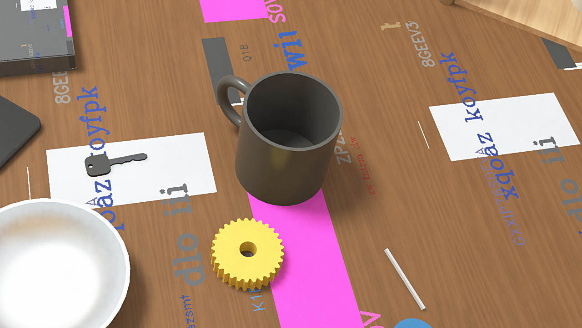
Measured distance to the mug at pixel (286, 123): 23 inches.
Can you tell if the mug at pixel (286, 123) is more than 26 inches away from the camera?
no

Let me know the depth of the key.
22 inches.

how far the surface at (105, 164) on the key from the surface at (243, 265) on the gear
5 inches

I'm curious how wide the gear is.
2 inches

